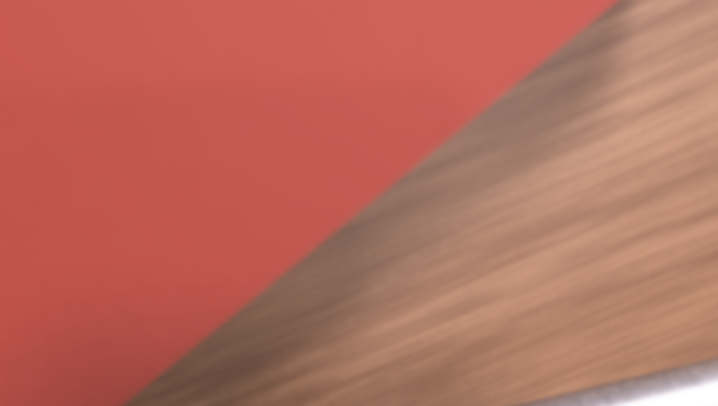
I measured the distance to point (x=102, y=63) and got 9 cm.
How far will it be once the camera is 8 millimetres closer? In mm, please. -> 82 millimetres
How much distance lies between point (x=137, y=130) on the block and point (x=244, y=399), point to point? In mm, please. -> ~80 millimetres
